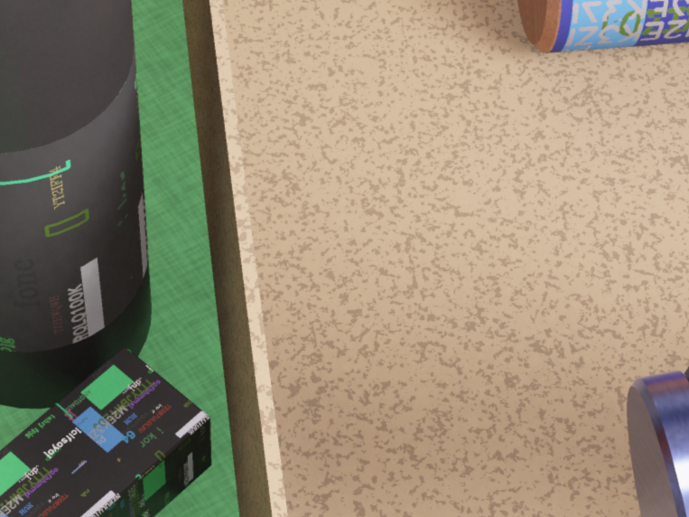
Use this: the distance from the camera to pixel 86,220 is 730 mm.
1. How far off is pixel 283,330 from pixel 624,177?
177 mm
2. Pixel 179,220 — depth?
880 mm
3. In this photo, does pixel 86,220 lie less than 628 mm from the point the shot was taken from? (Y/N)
N
